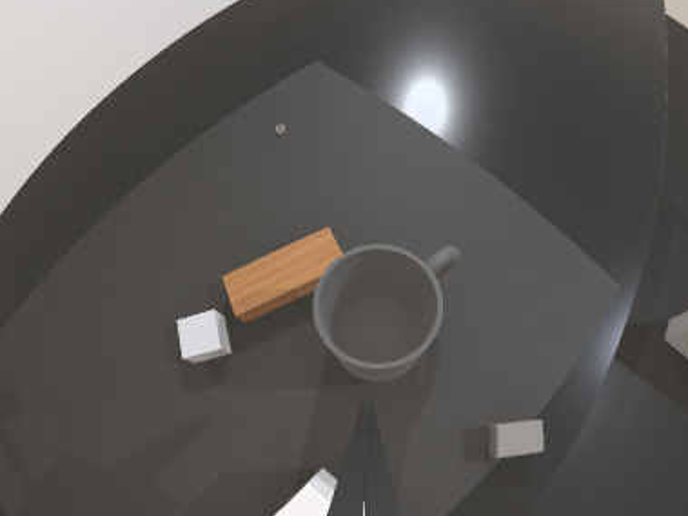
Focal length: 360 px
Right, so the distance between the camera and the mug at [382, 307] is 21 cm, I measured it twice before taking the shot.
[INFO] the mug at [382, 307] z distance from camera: 21 cm
